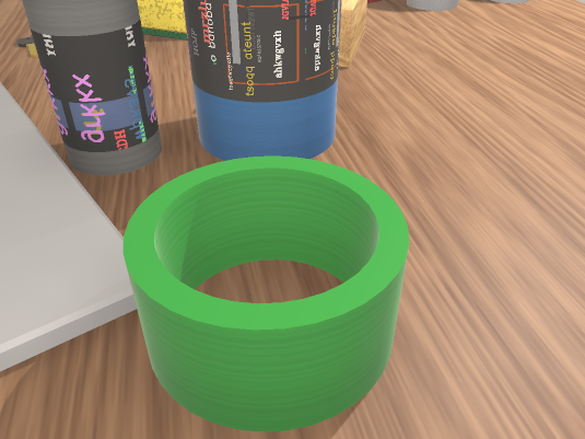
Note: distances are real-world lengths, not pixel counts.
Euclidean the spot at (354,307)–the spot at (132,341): 97mm
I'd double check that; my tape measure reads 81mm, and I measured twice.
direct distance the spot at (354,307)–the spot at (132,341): 81mm
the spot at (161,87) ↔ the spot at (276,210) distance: 191mm
